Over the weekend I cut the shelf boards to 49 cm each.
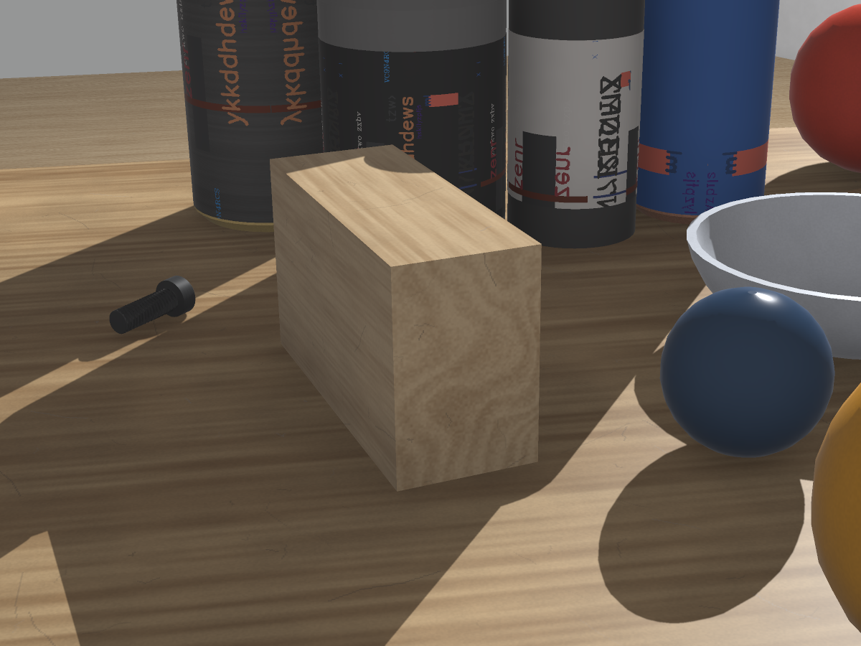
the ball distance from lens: 33 cm
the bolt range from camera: 43 cm
